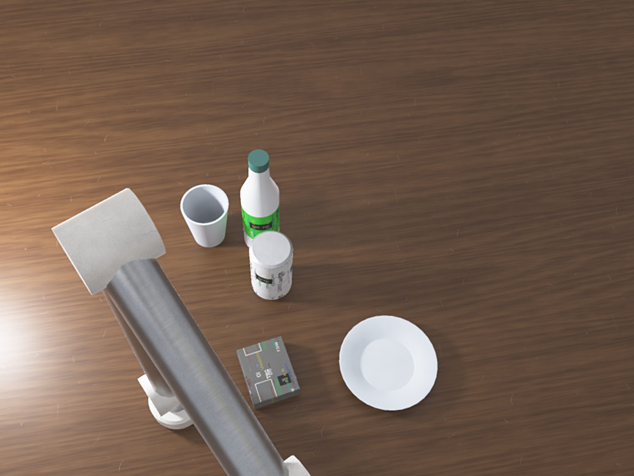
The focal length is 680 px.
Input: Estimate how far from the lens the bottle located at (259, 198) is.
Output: ~1.03m
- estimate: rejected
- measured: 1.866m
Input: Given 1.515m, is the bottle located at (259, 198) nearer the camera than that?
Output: No
